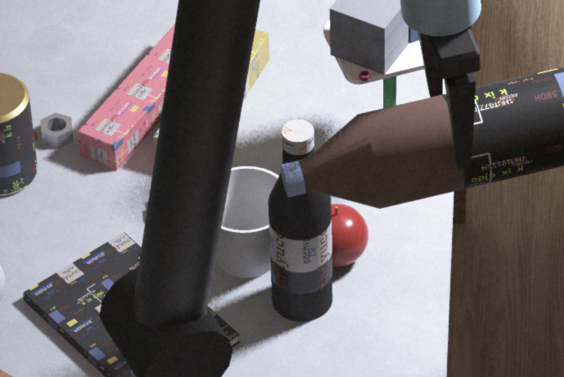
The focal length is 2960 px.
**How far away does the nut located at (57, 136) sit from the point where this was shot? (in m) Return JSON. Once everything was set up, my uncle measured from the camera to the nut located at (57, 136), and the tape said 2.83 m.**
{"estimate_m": 2.83}

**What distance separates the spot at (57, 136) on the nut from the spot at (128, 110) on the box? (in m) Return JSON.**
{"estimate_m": 0.07}

